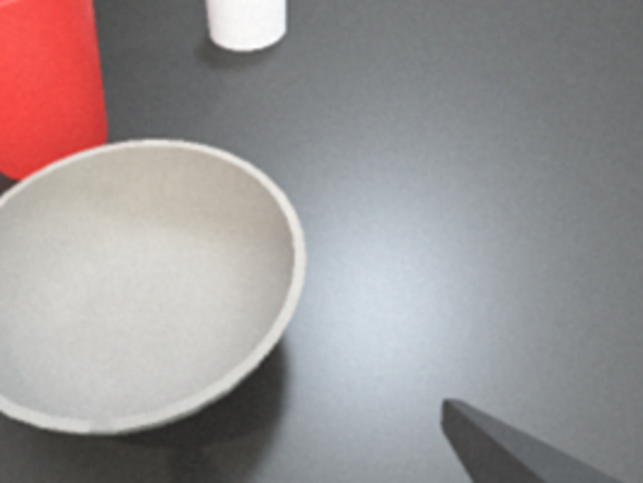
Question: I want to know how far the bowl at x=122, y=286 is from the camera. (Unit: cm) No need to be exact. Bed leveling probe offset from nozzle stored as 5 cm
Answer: 20 cm

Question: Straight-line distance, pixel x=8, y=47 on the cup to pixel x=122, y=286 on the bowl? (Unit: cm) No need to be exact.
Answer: 9 cm

